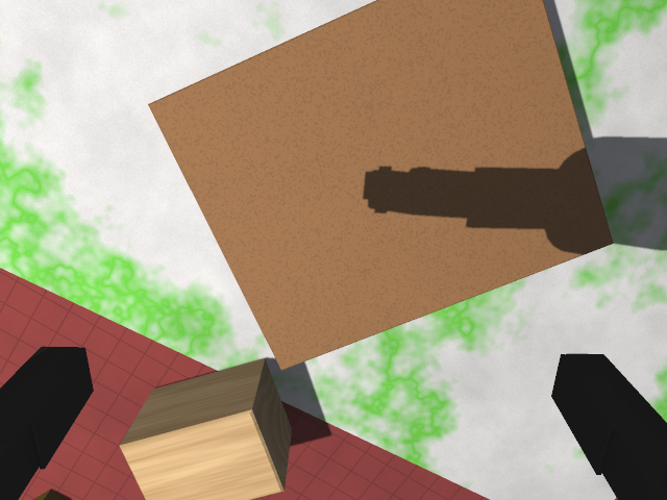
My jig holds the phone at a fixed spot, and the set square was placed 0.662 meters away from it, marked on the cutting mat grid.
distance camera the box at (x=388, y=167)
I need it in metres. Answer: About 0.274 m from the camera.
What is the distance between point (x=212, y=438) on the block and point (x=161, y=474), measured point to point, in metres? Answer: That's roughly 0.036 m.
